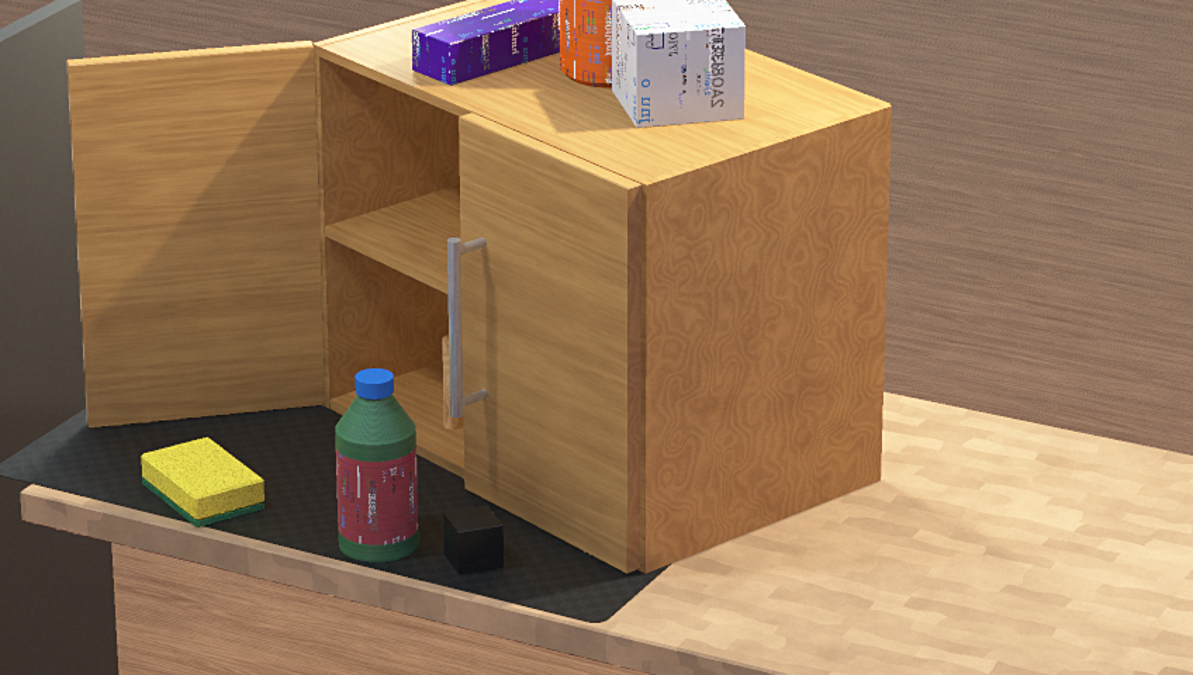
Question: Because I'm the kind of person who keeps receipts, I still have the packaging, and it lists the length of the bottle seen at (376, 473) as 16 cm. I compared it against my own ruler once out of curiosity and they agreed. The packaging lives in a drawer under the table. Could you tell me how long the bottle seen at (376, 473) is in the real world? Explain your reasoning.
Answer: Real size = 16.0 cm (as stated)
No estimate is needed, so the answer is 16.0 cm.
